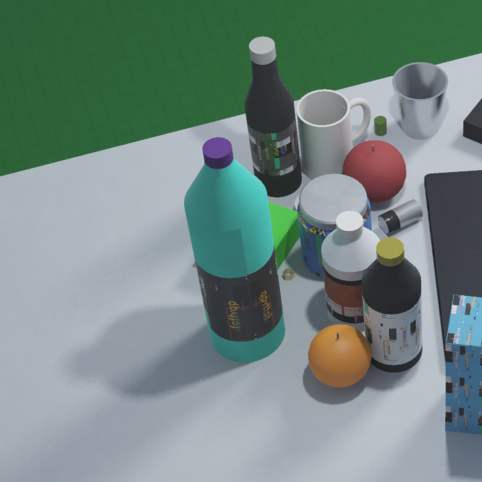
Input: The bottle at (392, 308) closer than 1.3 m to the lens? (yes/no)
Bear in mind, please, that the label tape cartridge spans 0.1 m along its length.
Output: no
